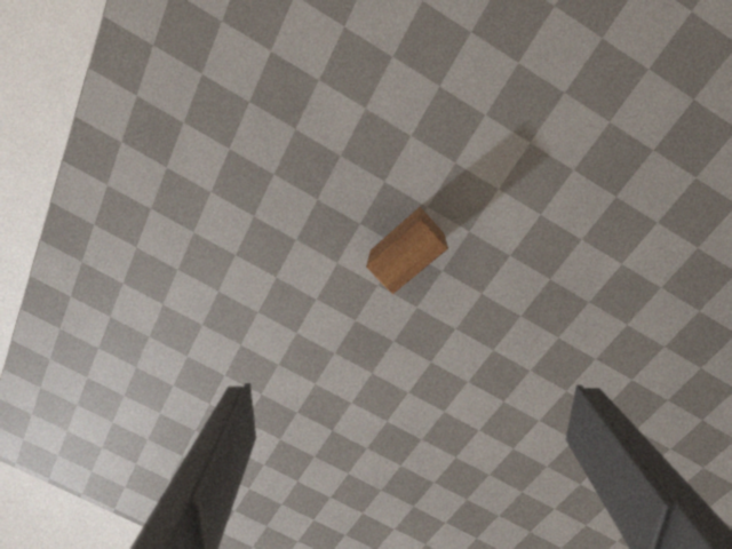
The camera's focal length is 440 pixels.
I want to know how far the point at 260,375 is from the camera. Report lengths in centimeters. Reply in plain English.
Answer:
The point at 260,375 sits about 33.1 centimetres away.
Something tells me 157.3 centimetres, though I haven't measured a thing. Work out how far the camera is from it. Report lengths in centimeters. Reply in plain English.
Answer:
Estimated at 33.1 centimetres.
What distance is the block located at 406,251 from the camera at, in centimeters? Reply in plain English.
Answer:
Roughly 25.1 centimetres from the viewpoint.
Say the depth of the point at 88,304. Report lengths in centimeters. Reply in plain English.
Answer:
32.2 centimetres or so.
